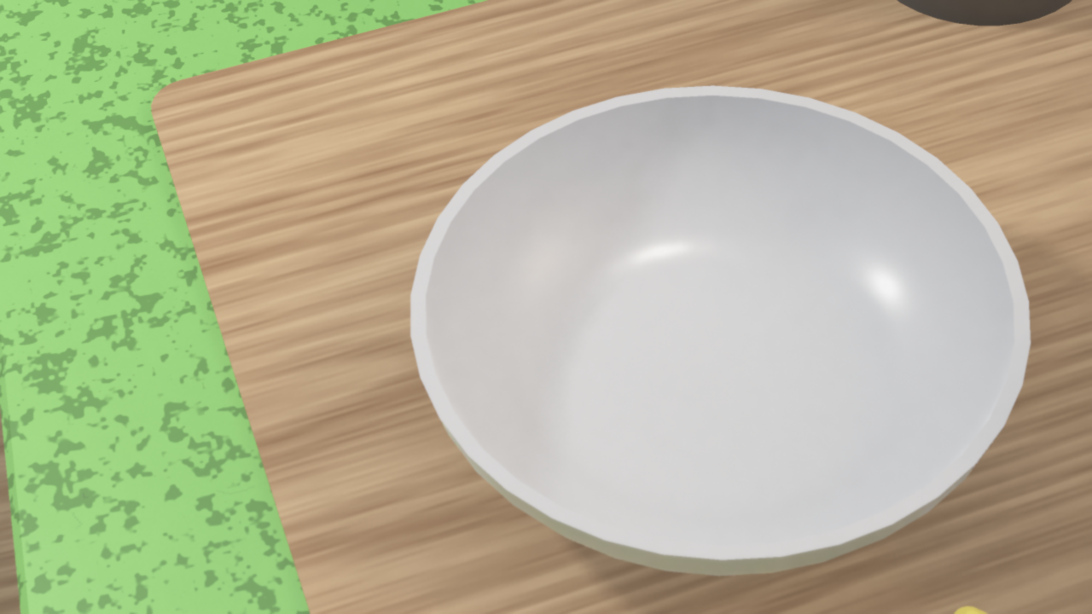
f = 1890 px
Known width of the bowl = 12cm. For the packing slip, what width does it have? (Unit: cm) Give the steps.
True size = 12.0 cm, as given
So the width is 12.0 cm.
